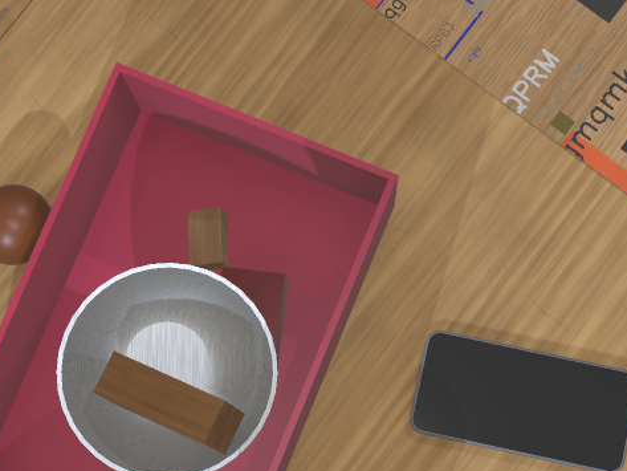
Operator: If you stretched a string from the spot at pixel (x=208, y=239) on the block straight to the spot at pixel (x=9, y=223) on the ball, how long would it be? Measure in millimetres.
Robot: around 137 mm
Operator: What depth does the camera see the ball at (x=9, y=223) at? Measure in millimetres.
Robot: around 1232 mm
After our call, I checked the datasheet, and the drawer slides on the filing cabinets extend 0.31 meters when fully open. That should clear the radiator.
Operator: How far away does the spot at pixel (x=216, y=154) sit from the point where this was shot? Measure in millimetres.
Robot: around 1290 mm
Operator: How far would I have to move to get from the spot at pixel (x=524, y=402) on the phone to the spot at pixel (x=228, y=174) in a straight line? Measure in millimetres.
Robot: around 265 mm
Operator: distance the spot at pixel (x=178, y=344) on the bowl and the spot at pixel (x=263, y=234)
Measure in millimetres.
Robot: around 115 mm
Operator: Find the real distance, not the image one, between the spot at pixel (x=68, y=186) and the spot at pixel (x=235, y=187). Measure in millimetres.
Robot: around 155 mm
